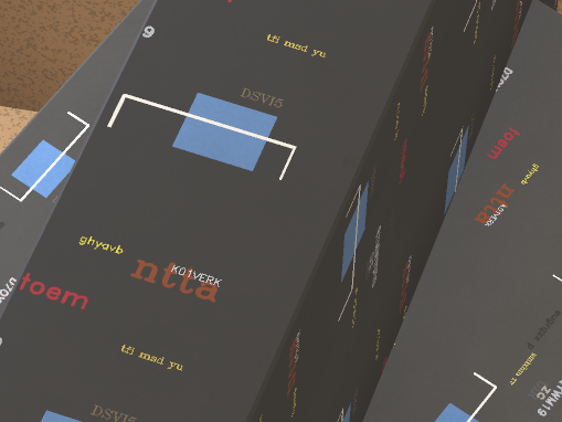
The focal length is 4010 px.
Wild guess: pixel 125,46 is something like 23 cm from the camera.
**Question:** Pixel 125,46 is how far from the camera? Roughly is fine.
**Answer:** Looks like 101 cm.

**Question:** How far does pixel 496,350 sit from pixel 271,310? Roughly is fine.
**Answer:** 15 cm

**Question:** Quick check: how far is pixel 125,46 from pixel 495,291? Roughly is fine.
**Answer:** The distance is about 11 cm.

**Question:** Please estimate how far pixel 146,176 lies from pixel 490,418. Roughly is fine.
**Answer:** Around 15 cm.

